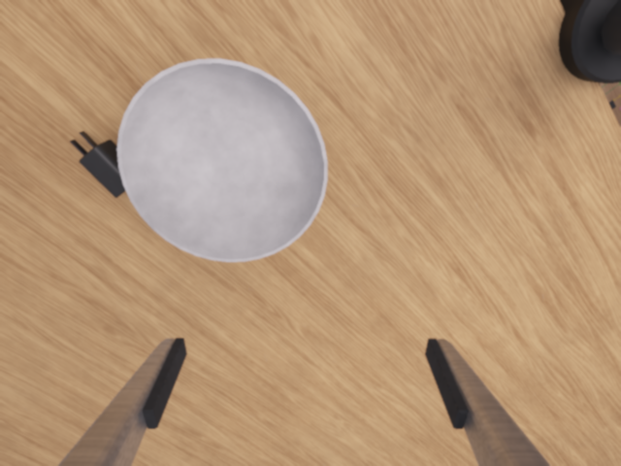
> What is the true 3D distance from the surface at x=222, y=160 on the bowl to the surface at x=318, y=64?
In the real scene, the surface at x=222, y=160 on the bowl and the surface at x=318, y=64 are separated by 125 mm, point to point.
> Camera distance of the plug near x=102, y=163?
Measured from the camera, the plug near x=102, y=163 is 322 mm away.
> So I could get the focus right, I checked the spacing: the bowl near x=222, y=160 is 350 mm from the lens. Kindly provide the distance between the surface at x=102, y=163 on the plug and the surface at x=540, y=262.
A straight line from the surface at x=102, y=163 on the plug to the surface at x=540, y=262 would be 468 mm long.
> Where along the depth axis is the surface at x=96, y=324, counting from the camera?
In camera coordinates, the surface at x=96, y=324 has a depth of 442 mm.
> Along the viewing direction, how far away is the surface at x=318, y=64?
In camera coordinates, the surface at x=318, y=64 has a depth of 317 mm.
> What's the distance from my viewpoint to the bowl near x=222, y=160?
In camera coordinates, the bowl near x=222, y=160 has a depth of 350 mm.
